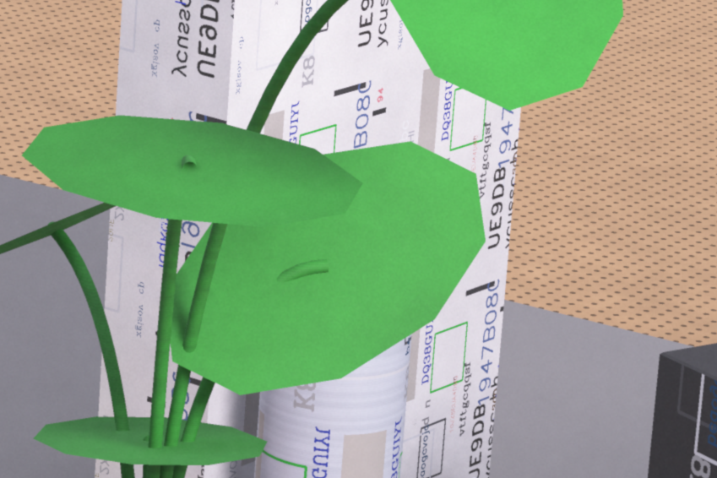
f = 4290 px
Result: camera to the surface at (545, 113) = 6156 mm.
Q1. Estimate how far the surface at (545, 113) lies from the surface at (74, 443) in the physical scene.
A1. 4647 mm

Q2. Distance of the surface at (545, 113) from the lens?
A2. 6156 mm

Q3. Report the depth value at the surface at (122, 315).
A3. 1985 mm

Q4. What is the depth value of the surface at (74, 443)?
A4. 1530 mm

